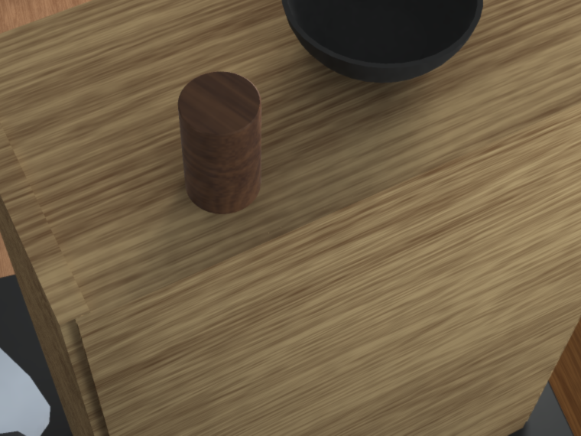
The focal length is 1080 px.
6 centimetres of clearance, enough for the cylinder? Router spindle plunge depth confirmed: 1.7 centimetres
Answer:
Yep
